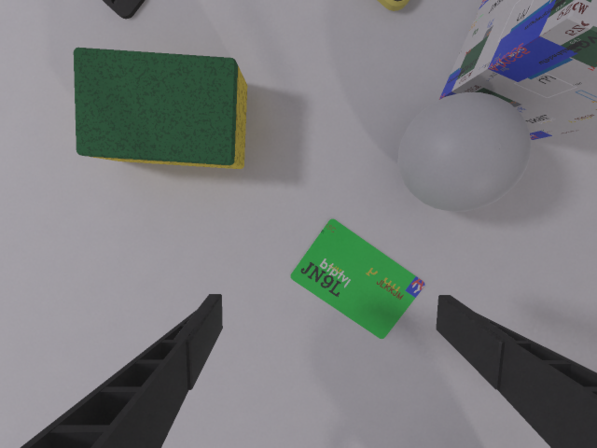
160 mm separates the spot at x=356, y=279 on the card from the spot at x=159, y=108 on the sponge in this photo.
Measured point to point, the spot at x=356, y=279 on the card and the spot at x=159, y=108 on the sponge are 160 mm apart.
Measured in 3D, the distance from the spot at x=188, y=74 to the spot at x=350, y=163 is 108 mm.
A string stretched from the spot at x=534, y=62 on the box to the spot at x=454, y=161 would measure 50 mm.
